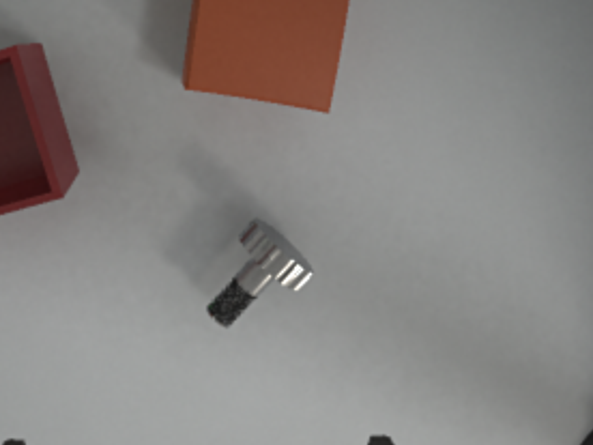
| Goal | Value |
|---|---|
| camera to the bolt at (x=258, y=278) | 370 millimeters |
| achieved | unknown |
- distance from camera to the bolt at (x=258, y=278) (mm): 241
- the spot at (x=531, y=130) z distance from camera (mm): 278
